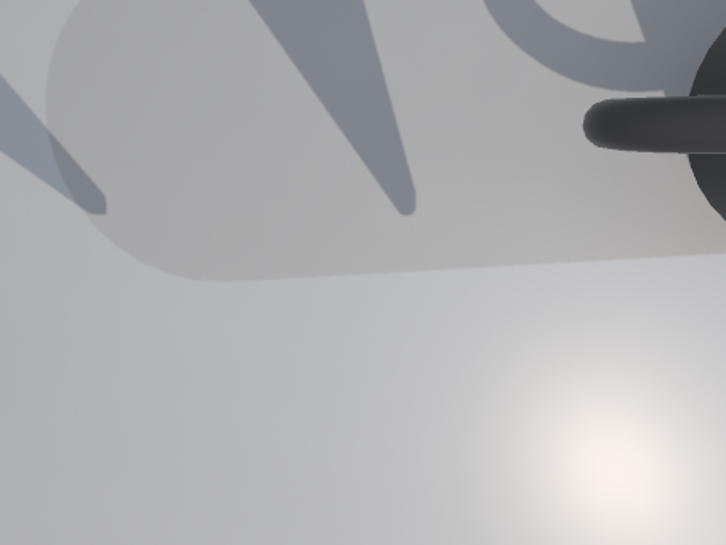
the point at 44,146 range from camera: 196 millimeters
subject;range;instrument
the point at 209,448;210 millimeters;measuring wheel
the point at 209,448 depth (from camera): 210 millimeters
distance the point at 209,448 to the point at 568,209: 121 millimeters
